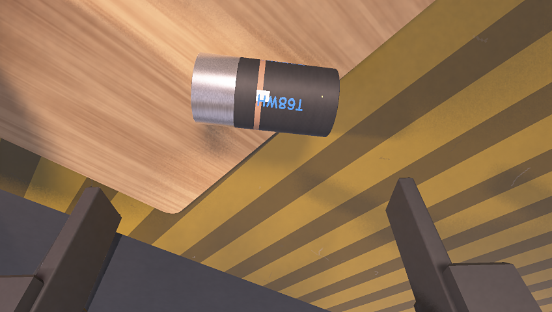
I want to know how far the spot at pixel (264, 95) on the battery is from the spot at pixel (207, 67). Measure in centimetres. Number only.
2.1

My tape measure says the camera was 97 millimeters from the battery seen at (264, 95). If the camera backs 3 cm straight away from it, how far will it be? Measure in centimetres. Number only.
12.7

